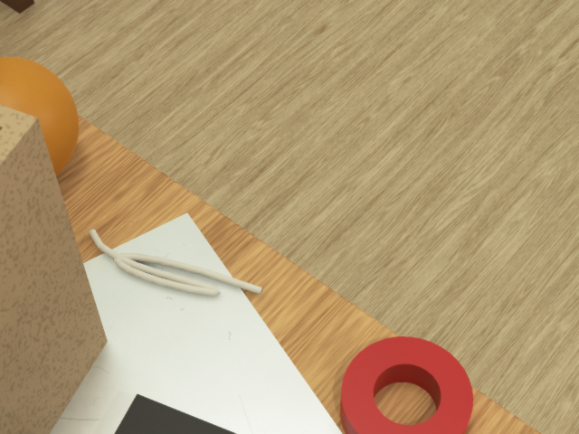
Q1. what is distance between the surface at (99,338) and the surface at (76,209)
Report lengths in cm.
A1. 9.4

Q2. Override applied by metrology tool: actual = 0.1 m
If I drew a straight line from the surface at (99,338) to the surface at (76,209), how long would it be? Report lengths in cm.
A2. 10

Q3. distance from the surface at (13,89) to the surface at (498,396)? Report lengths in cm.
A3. 114

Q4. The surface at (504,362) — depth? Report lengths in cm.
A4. 157.9

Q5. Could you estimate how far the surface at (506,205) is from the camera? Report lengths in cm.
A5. 176

